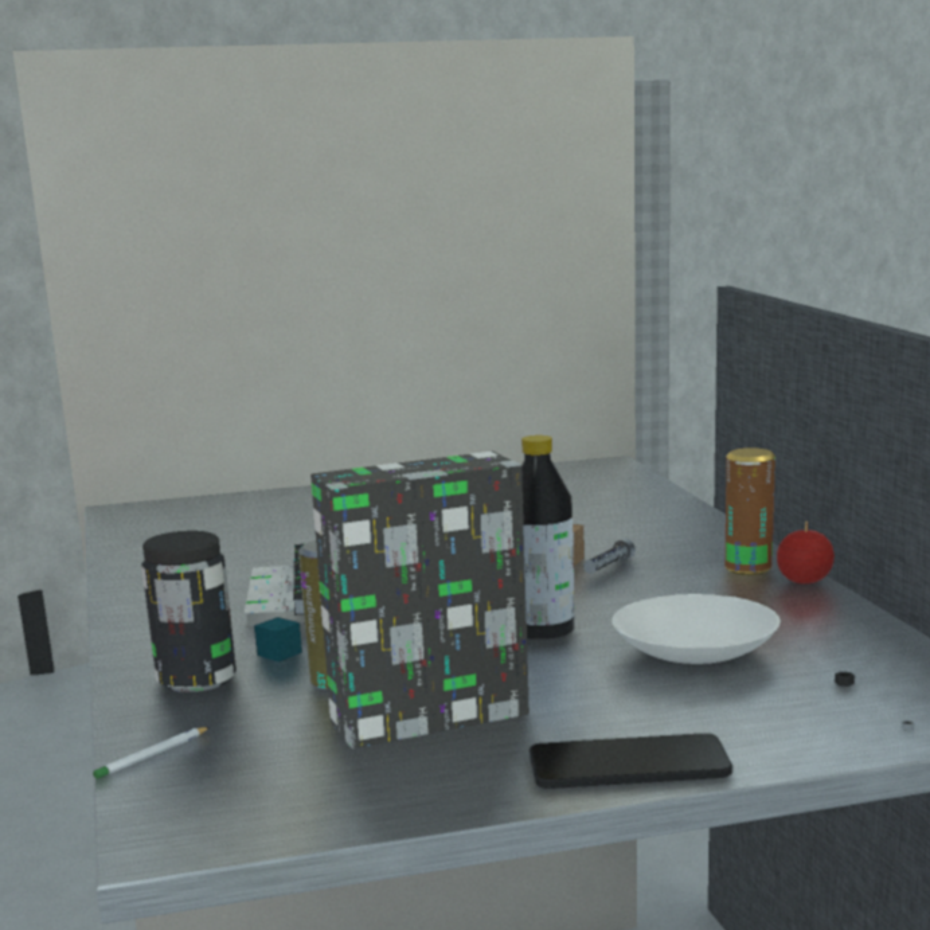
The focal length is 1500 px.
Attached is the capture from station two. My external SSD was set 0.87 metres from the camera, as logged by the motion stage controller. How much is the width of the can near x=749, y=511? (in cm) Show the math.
Distance ≈ 165.2 cm
Opposite edges: (726, 511), (773, 512)
Size in pixels = √((773 - 726)² + (512 - 511)²) = 47 px
Real size = distance · size in pixels / focal length = 165.2 · 47 / 1500 = 5.2 cm
